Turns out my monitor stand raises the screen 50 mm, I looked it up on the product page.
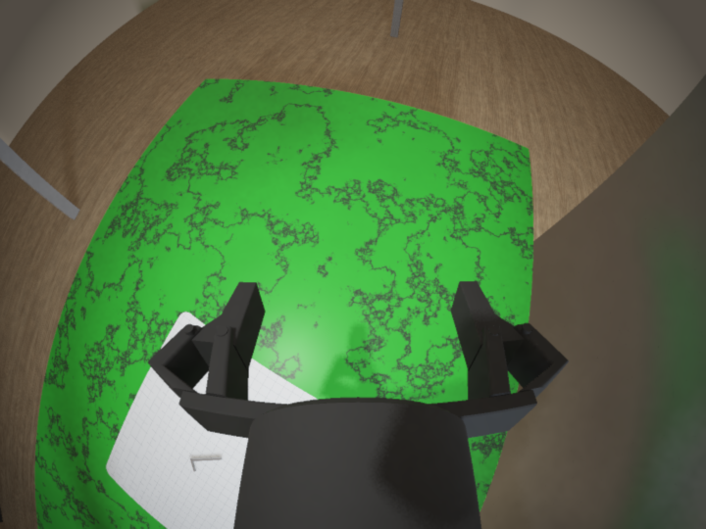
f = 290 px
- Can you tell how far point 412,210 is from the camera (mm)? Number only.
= 366
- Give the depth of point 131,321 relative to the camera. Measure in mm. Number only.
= 299
